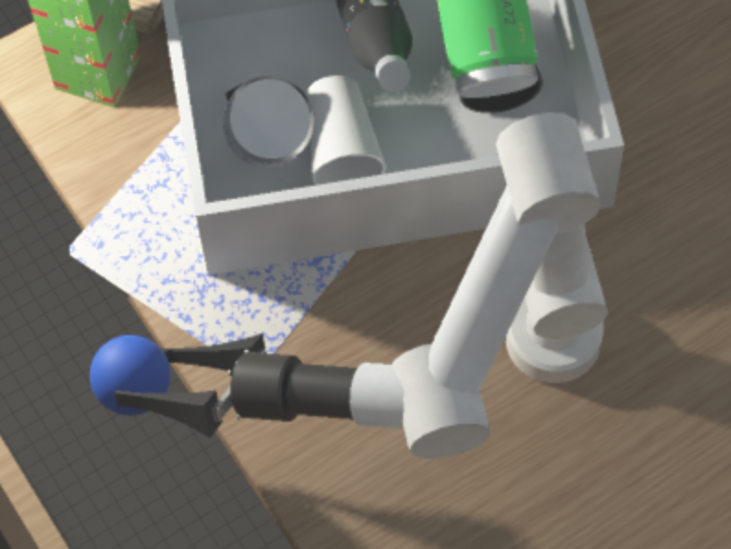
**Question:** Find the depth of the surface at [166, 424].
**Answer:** 2.85 m.

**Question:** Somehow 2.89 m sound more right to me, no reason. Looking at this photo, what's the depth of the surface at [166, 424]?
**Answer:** 2.85 m.

